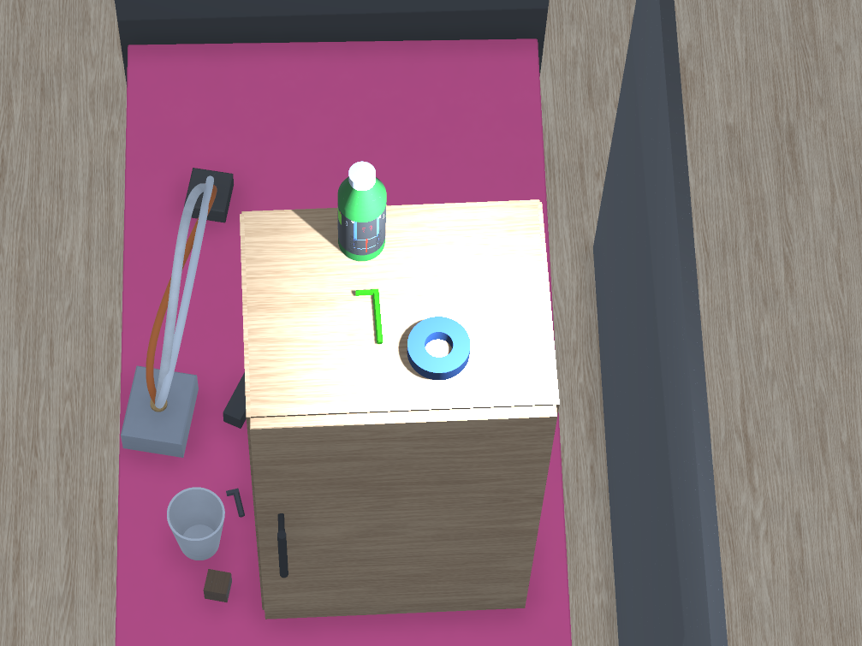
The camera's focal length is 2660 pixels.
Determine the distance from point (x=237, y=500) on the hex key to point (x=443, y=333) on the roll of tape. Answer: Around 0.67 metres, point to point.
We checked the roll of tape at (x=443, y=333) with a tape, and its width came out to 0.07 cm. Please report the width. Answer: 0.07 cm can't be right. It looks like about 0.07 metres.
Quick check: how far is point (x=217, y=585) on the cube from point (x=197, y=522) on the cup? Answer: Roughly 0.1 metres in a straight line.
